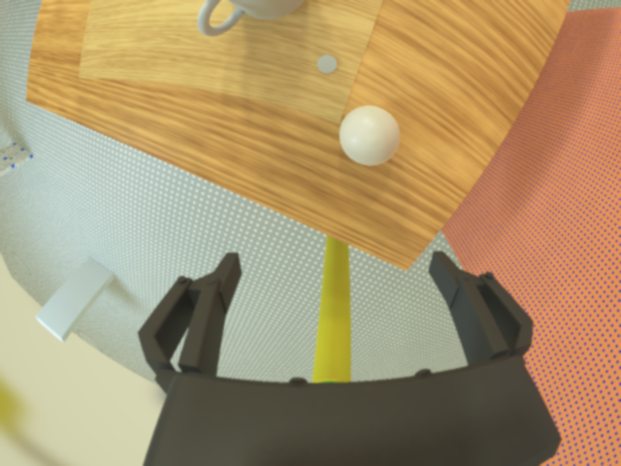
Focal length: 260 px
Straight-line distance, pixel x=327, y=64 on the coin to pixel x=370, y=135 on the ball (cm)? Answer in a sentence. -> The straight-line distance between pixel x=327, y=64 on the coin and pixel x=370, y=135 on the ball is 9.1 cm.
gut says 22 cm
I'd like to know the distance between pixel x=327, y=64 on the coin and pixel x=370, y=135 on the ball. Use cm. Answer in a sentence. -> A straight line from pixel x=327, y=64 on the coin to pixel x=370, y=135 on the ball would be 9.1 cm long.
